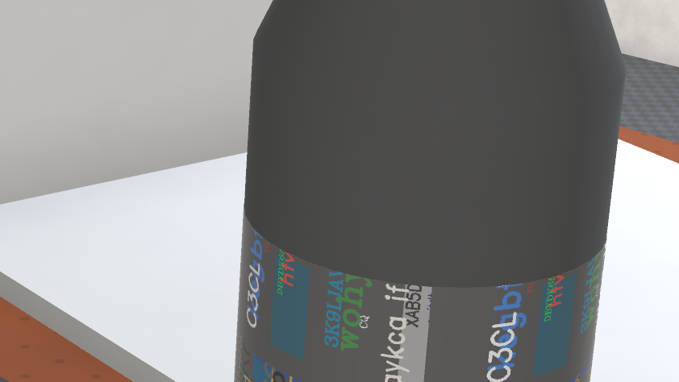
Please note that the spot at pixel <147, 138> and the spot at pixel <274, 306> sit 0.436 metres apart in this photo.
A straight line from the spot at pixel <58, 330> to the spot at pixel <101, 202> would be 0.101 metres long.
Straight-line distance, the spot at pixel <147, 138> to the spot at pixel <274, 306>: 0.436 metres.
